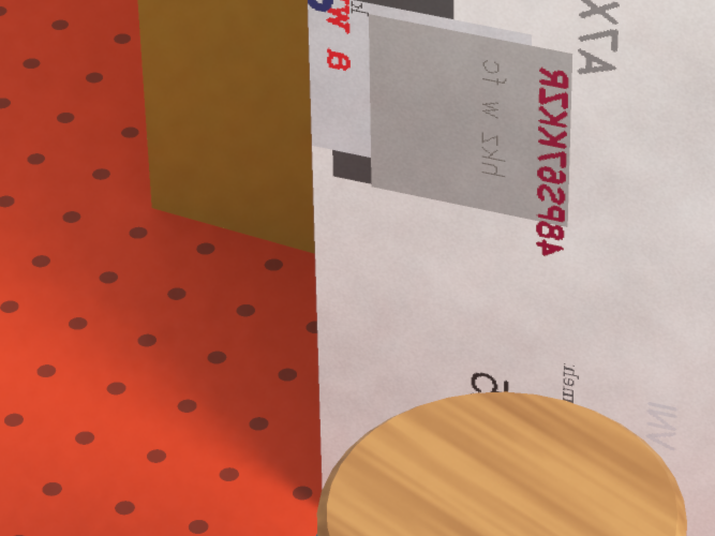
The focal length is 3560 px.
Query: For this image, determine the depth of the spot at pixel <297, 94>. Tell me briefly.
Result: Approximately 37 inches.
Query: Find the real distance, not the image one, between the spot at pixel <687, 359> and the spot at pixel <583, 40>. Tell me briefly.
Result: 4 inches
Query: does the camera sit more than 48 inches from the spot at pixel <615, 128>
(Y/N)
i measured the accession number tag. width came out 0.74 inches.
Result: N
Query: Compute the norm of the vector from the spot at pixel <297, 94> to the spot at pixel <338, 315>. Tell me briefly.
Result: approx 4 inches
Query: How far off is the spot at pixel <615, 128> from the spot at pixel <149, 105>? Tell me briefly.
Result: Around 8 inches, point to point.
